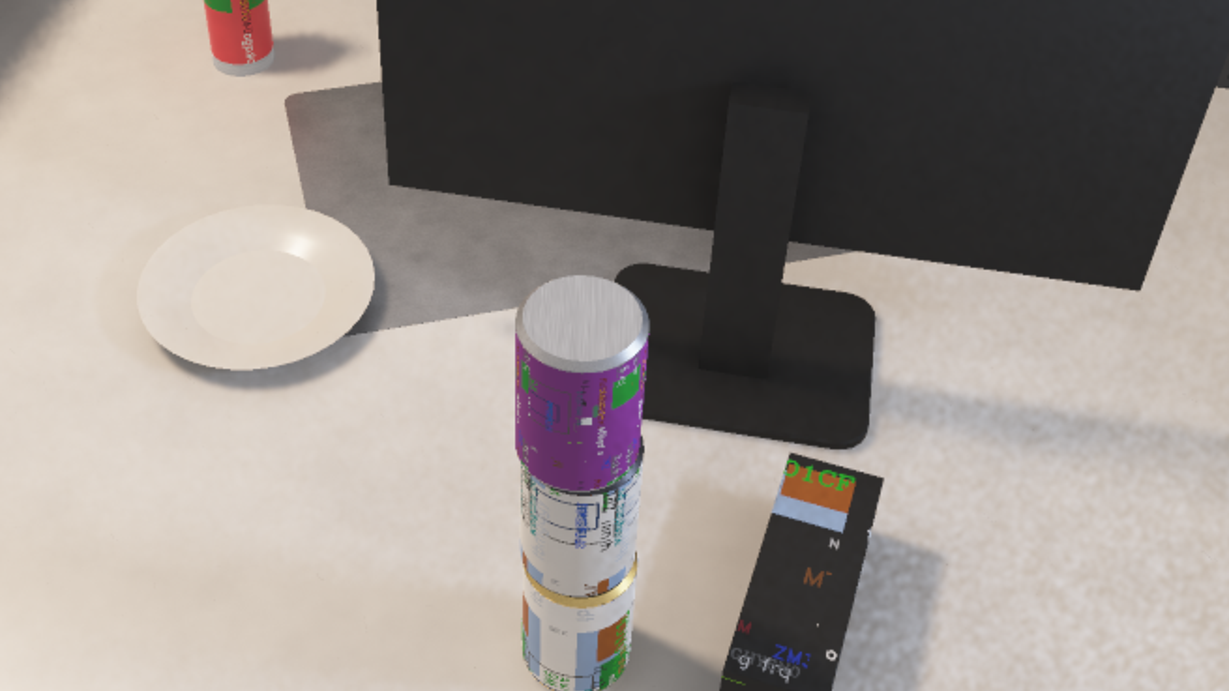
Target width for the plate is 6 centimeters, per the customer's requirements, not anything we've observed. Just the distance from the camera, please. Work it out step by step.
Physical size ~ 19.6 cm
Edge pixels: (137, 286), (371, 286)
Size in pixels = 371 - 137 = 234 px
Focal length ~ 1590 px
Depth = focal length * physical size / size in pixels = 1590 * 19.6 / 234 = 133.2 cm
